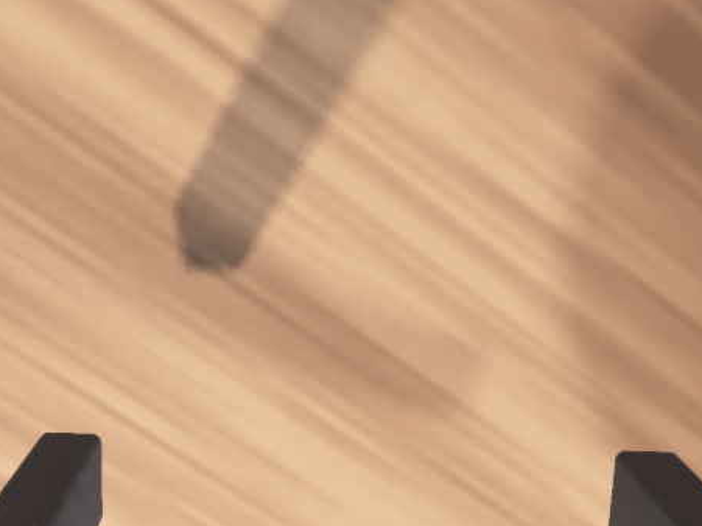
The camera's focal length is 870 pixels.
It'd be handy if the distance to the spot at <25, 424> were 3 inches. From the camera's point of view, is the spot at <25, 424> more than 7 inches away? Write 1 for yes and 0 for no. 0
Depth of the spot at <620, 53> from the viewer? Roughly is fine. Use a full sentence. Seen from the camera, the spot at <620, 53> lies at a depth of 5 inches.
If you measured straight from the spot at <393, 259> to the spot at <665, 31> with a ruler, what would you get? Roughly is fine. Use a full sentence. Measured in 3D, the distance from the spot at <393, 259> to the spot at <665, 31> is 2 inches.
